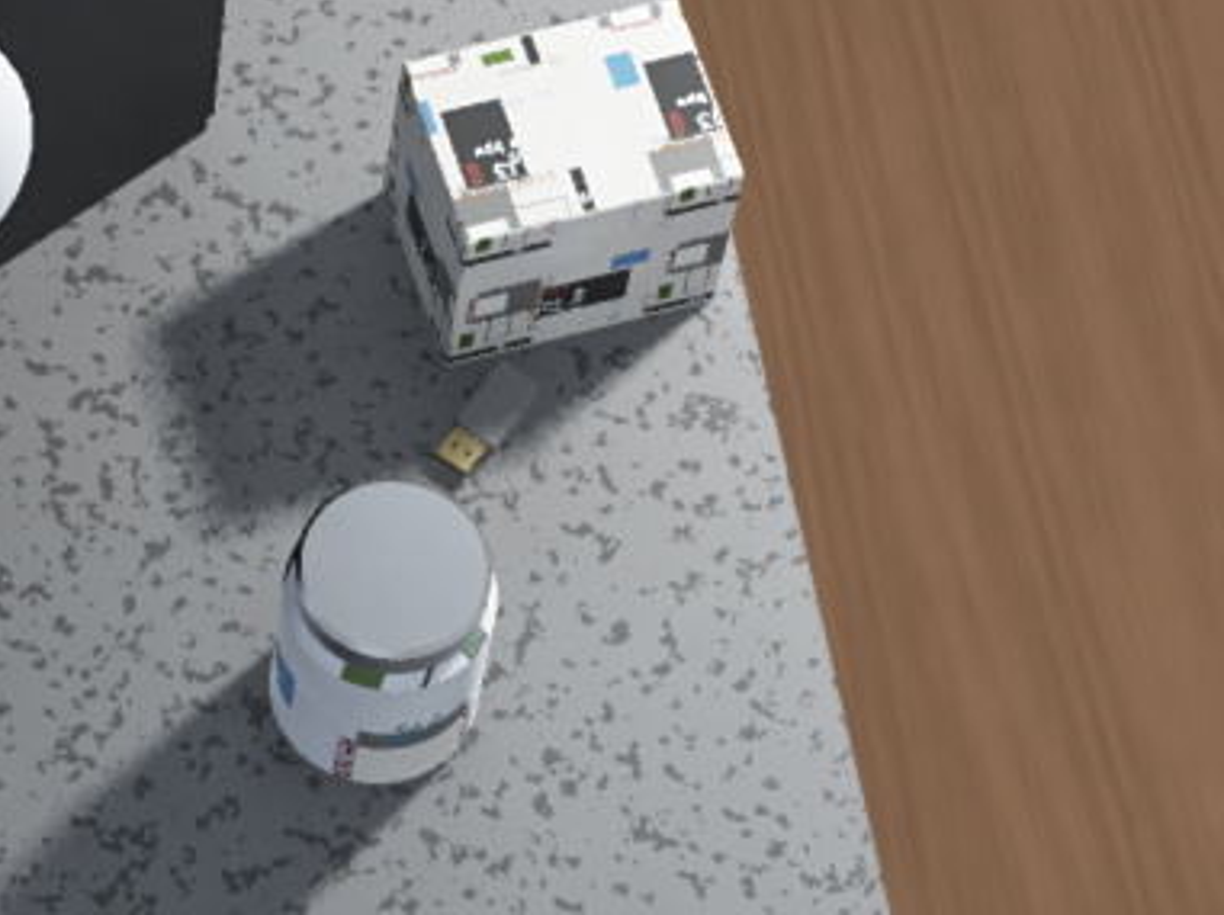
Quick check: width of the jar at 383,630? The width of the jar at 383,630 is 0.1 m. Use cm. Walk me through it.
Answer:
Actual span = 10.0 cm (from the question)
Answer: 10.0 cm
